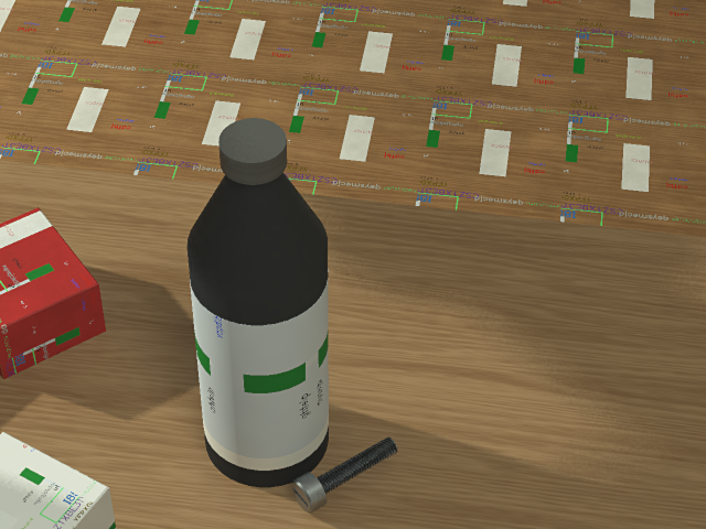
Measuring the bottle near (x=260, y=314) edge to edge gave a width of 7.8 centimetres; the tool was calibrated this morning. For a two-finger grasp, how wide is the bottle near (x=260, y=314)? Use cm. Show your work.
Physical size = 7.8 cm (given)
There's nothing to calculate: the width is 7.8 cm.
